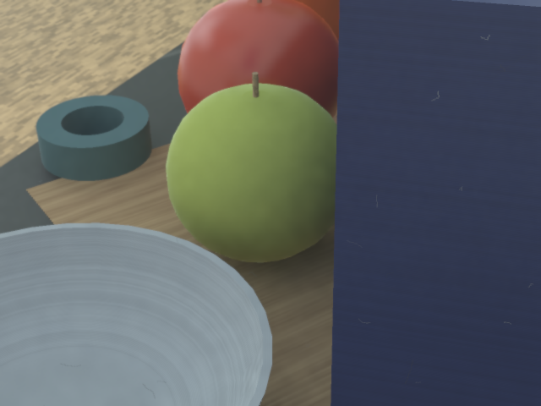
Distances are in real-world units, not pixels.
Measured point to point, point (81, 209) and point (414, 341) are 23.4 centimeters apart.
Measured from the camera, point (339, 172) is 22.3 centimeters away.
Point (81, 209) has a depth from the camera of 43.8 centimeters.
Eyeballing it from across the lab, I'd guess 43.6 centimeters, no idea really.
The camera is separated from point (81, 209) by 43.8 centimeters.
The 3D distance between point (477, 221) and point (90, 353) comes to 18.1 centimeters.
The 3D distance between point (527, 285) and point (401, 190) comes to 4 centimeters.
